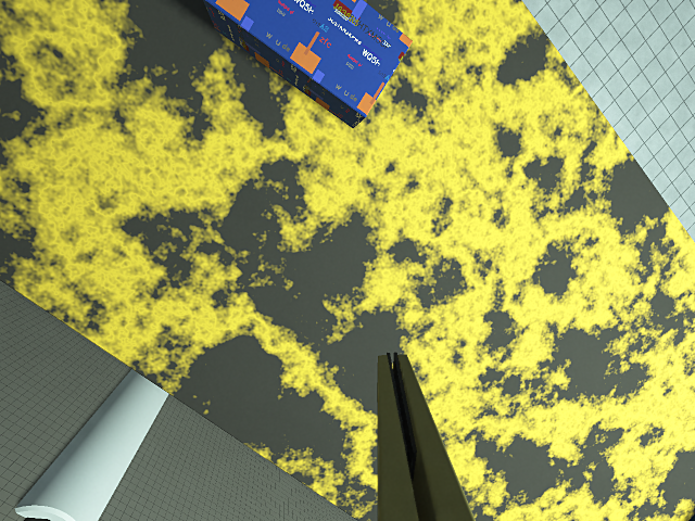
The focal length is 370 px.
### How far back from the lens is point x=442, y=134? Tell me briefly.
Approximately 14.5 inches.

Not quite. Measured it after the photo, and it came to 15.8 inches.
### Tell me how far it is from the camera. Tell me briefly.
According to the information above, 15.8 inches.

